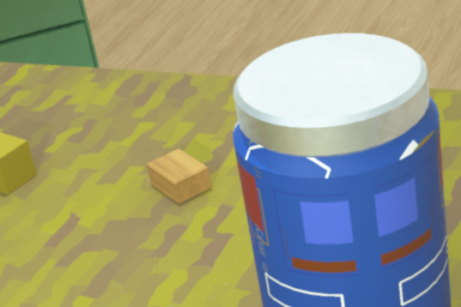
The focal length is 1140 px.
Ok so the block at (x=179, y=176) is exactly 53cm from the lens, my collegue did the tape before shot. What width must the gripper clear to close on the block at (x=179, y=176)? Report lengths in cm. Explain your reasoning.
Depth ≈ 53.0 cm (as stated)
Endpoints: (156, 187), (202, 164)
Size in pixels = √((202 − 156)² + (187 − 164)²) = 51 px
True size = depth × size in pixels ÷ focal length = 53.0 × 51 ÷ 1140 = 2.4 cm
